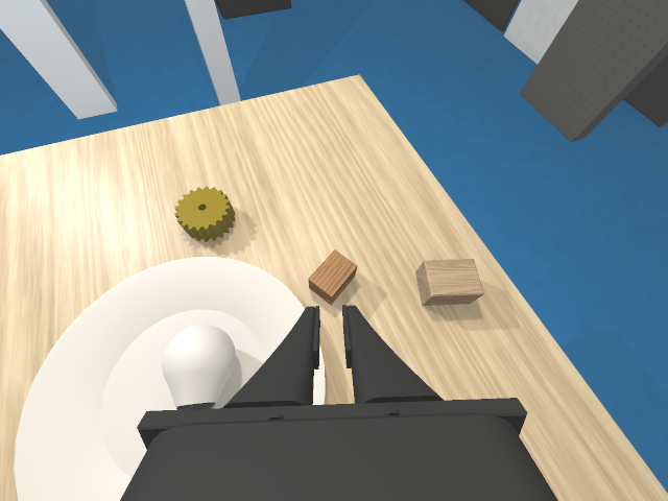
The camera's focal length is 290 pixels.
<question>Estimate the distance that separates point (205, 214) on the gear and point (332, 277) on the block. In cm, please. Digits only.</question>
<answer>14</answer>
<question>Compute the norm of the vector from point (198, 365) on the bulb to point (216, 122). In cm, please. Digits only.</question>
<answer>31</answer>
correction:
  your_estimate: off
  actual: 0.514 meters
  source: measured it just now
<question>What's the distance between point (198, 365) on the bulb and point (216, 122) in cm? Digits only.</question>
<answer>51.4</answer>
